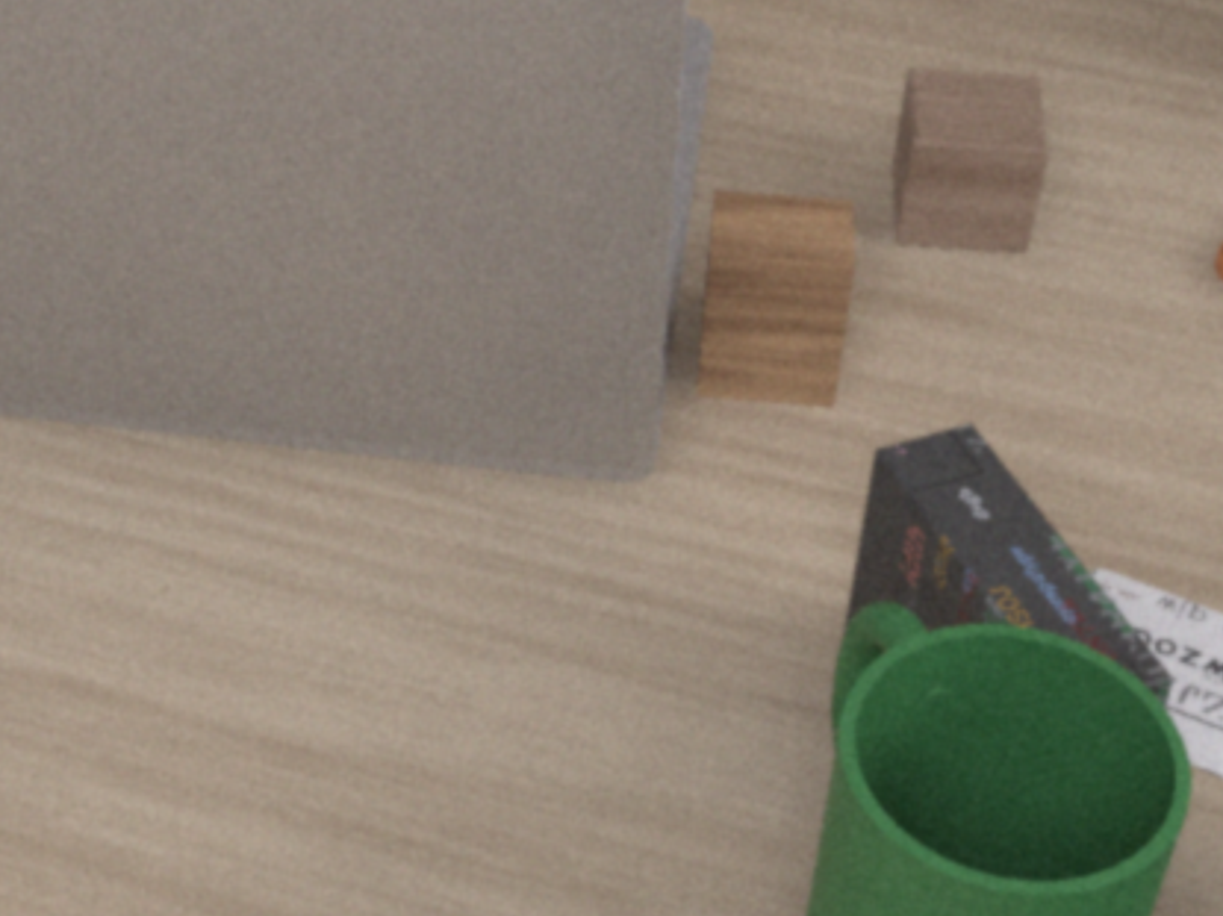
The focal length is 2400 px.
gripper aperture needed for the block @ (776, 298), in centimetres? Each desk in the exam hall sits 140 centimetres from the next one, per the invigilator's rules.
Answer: Approx. 3.9 centimetres
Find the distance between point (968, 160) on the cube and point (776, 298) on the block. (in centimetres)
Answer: Approx. 9.6 centimetres
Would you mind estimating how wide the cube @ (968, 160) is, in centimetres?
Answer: Approx. 4.5 centimetres
